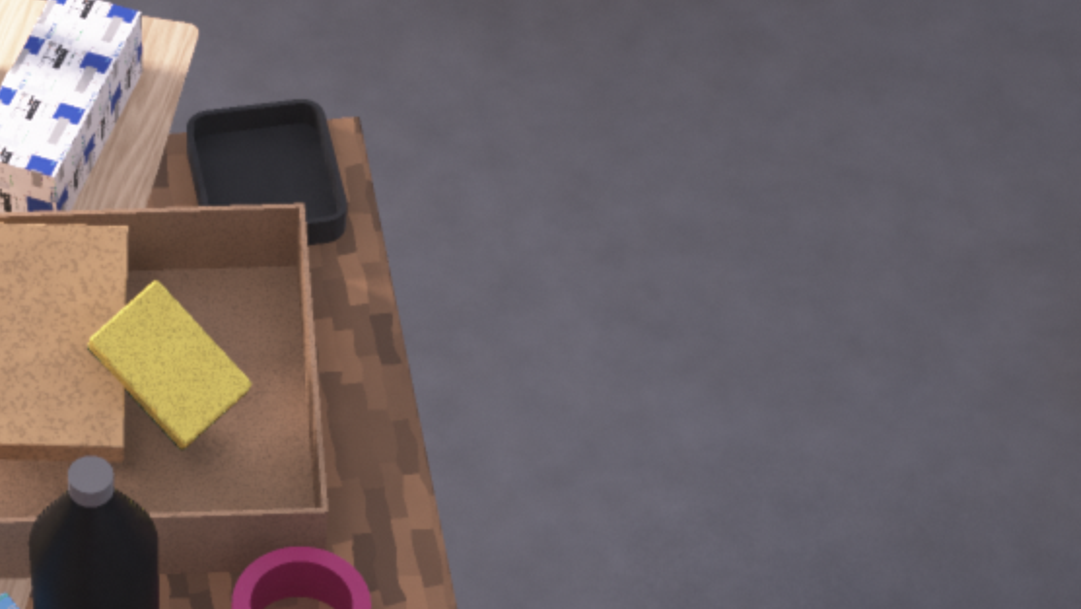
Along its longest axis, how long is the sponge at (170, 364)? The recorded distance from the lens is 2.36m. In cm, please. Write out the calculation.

Distance from the camera: about 236.0 cm (given)
Opposite edges: (119, 311), (216, 417)
Size in the image = sqrt((216 - 119)^2 + (417 - 311)^2) = 144 px
Focal length: about 3130 px
Physical size = distance from the camera * size in the image / focal length = 236.0 * 144 / 3130 = 10.9 cm
